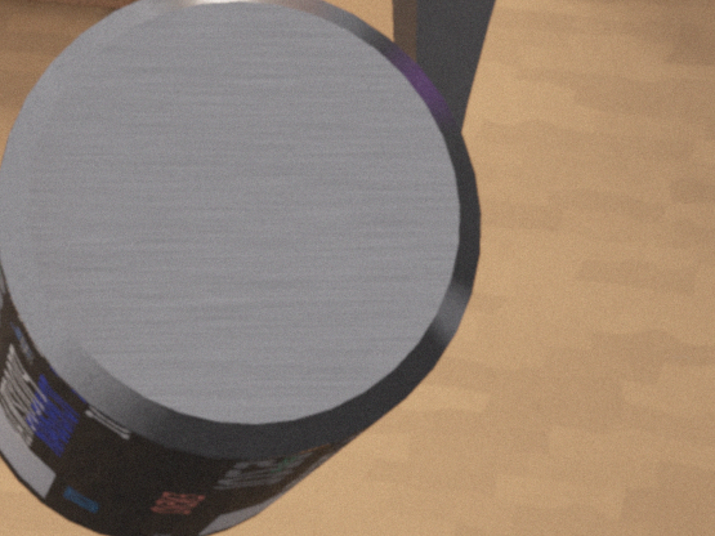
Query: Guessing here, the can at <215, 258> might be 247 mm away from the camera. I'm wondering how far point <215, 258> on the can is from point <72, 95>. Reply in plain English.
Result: Between point <215, 258> on the can and point <72, 95>, the distance is 29 mm.
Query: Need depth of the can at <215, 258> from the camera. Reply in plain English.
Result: Seen from the camera, the can at <215, 258> lies at a depth of 327 mm.
